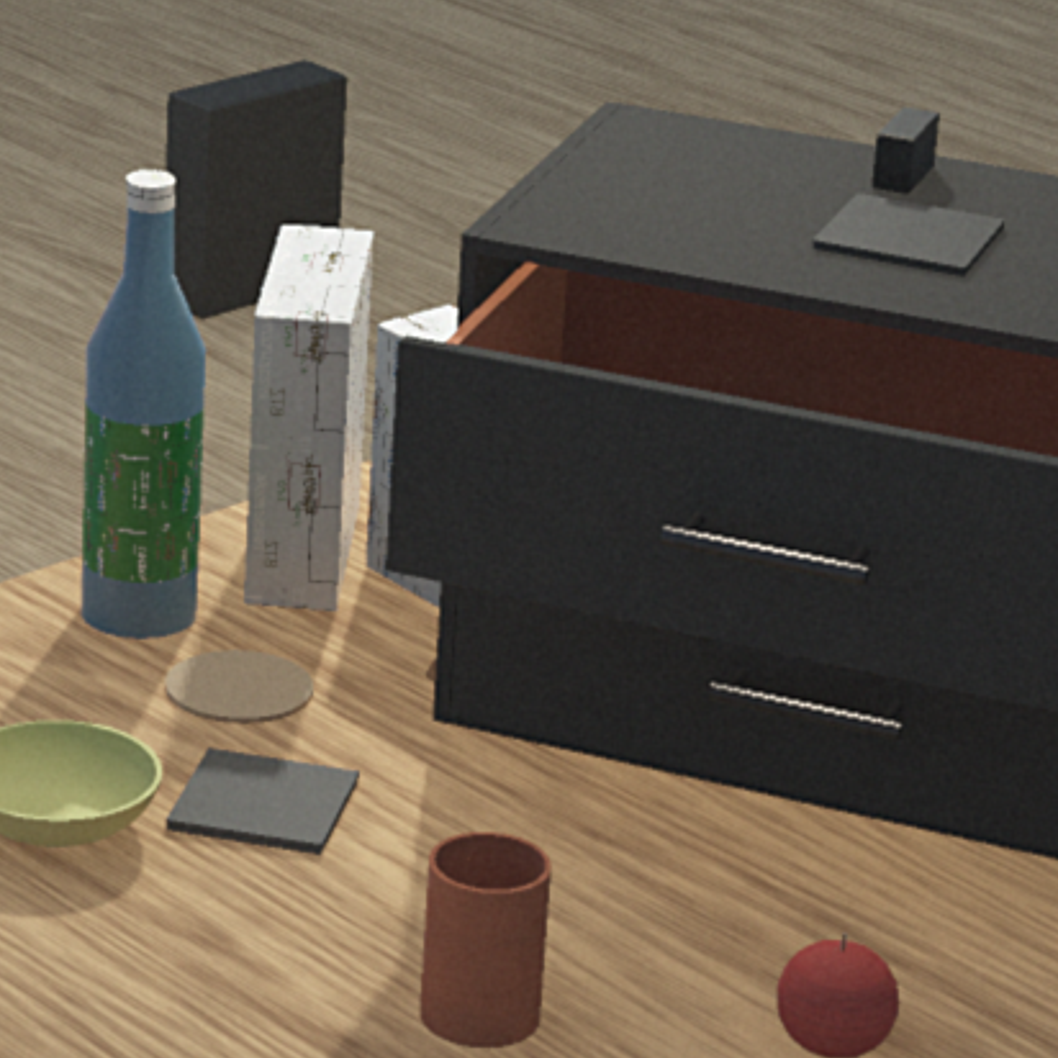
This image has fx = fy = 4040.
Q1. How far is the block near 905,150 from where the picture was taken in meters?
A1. I'd say 2.47 metres.

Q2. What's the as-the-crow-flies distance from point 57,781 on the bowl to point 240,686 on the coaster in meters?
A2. I get 0.17 metres.

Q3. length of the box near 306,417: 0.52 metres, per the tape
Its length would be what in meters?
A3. It's 0.52 metres long.

